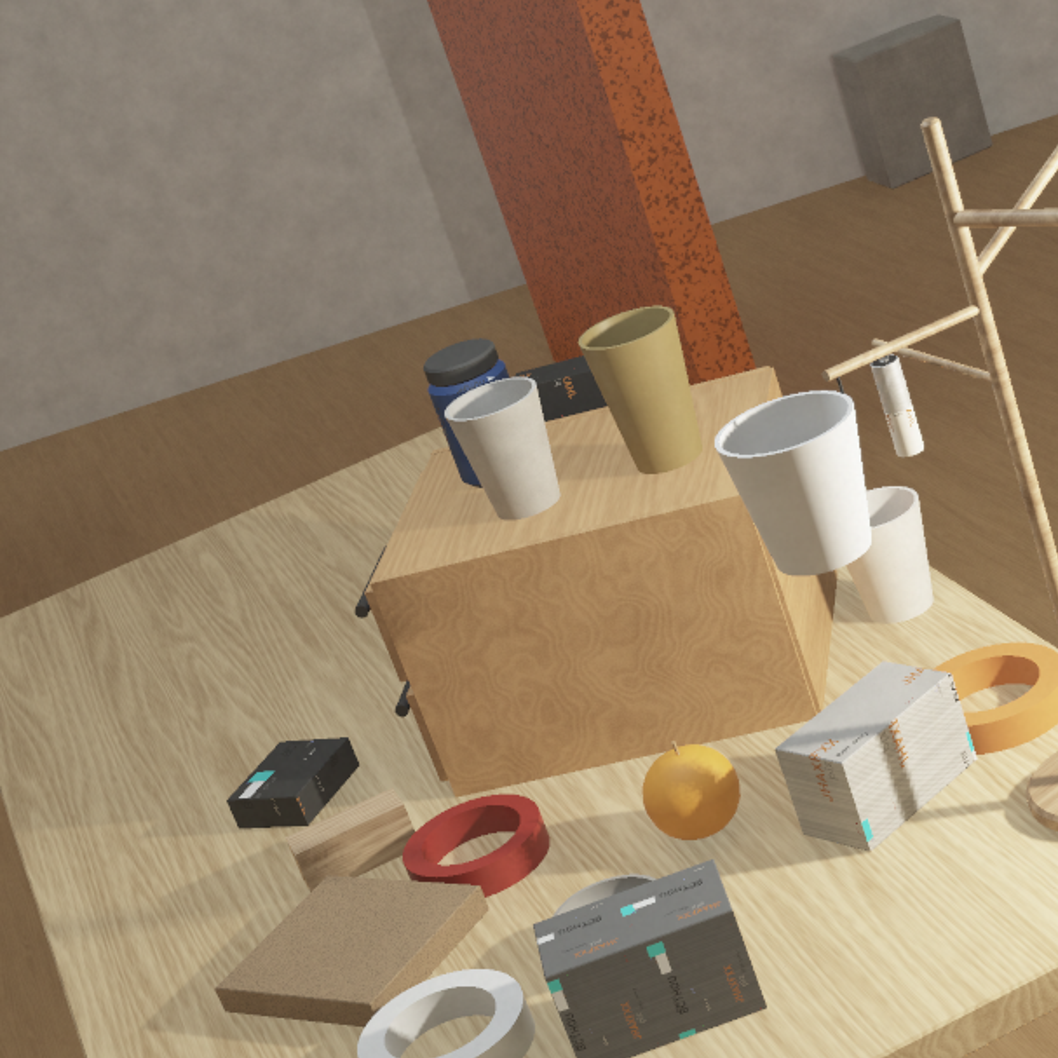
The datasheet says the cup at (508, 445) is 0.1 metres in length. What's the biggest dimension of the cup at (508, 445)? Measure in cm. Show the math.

Physical span ~ 10.0 cm (given)
There's nothing to calculate: the length is 10.0 cm.
